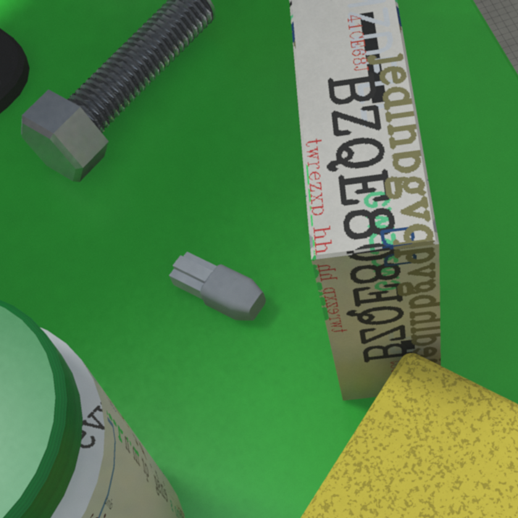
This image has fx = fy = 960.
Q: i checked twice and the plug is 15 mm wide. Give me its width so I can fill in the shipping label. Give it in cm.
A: 1.5 cm
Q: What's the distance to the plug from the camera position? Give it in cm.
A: 33.2 cm
